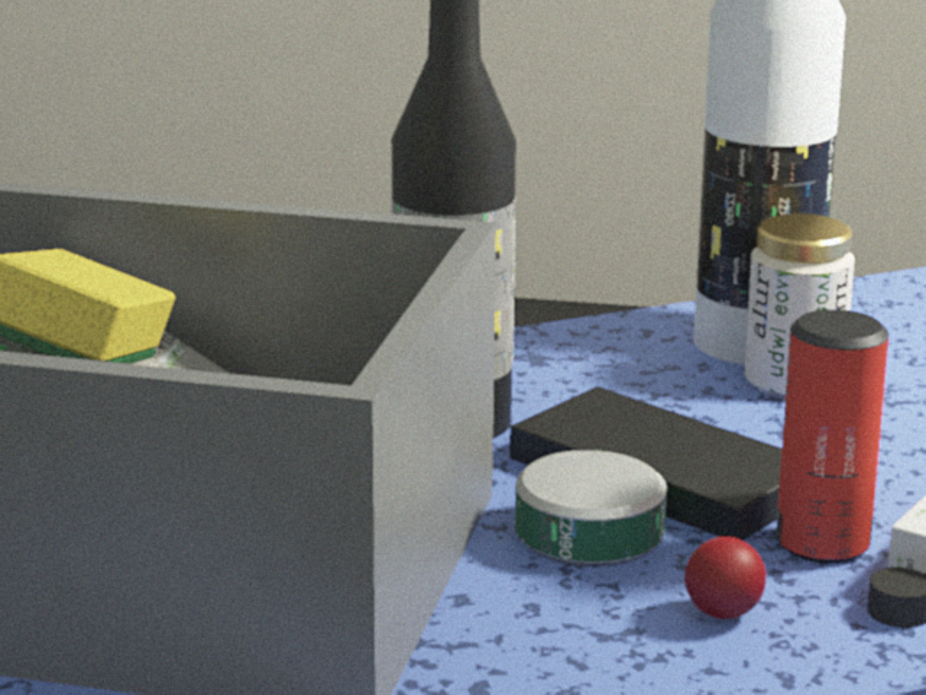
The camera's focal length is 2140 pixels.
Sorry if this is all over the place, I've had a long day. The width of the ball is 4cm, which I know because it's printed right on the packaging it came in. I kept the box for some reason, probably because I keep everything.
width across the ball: 4cm.
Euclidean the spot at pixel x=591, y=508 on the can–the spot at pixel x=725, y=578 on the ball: 10cm.
